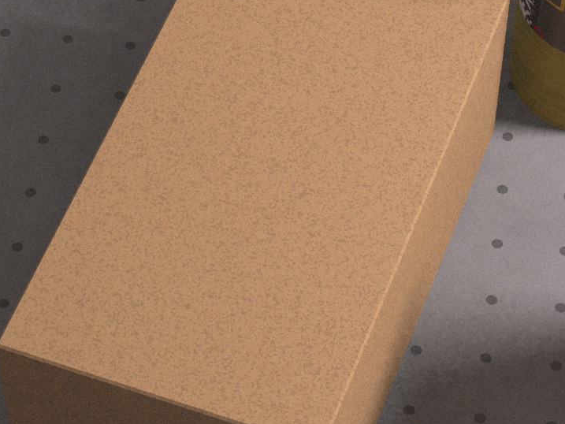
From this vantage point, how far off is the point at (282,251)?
69.8 cm

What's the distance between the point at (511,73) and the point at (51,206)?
17 cm

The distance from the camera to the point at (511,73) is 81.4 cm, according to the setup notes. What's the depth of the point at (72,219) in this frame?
69.2 cm

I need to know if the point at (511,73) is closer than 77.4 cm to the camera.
no

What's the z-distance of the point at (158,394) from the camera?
65.7 cm

